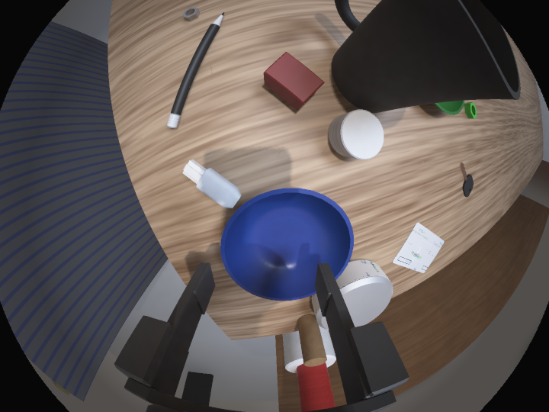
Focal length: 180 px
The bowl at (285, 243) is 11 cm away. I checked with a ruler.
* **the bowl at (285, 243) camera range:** 11 cm
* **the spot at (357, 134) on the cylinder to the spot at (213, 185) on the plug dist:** 7.6 cm
